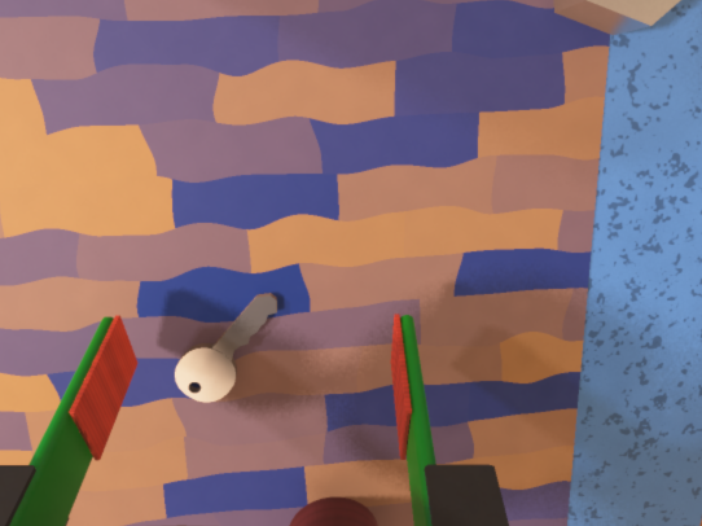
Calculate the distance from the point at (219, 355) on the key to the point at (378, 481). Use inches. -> 3
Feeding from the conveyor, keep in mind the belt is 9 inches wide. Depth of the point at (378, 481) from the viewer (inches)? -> 7
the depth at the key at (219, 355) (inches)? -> 6
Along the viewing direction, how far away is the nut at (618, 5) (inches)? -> 5
